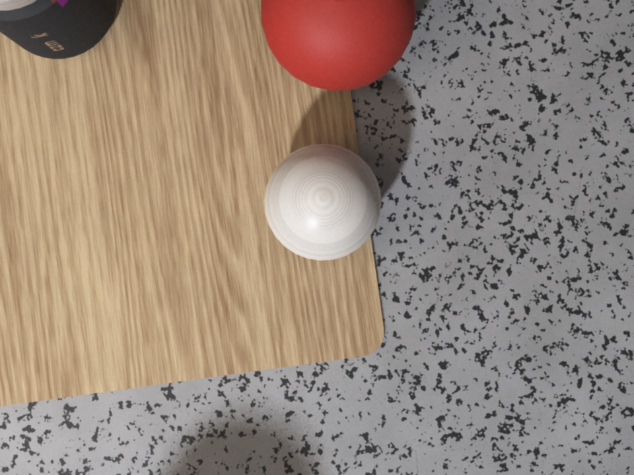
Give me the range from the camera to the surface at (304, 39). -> The distance between the lens and the surface at (304, 39) is 39 centimetres.
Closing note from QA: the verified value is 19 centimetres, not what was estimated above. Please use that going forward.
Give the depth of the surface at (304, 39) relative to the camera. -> The camera depth at the surface at (304, 39) is 19 centimetres.
